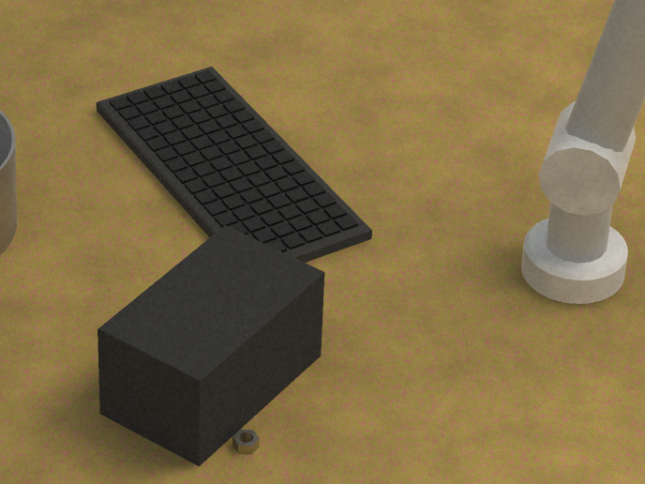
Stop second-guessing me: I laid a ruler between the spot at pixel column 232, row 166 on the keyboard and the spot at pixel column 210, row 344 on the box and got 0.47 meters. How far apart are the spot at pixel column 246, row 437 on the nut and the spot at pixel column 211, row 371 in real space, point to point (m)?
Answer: Straight line: 0.13 meters.
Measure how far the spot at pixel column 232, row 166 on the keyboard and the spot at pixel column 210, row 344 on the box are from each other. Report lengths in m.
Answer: 0.47 meters, going by the figure you gave.
